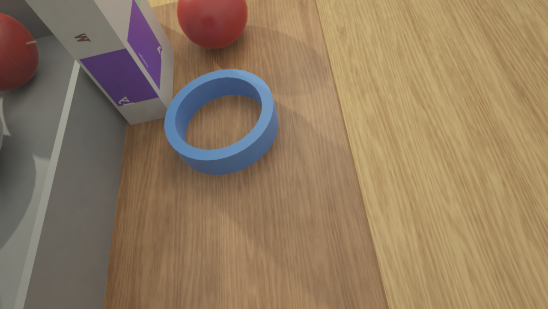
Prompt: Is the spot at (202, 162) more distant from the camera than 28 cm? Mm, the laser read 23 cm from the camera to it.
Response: nope

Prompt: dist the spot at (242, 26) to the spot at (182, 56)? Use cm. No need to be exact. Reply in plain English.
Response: 6 cm

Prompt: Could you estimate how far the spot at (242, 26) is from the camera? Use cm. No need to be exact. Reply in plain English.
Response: That's 28 cm.

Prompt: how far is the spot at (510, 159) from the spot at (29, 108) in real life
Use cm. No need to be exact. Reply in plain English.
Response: 74 cm

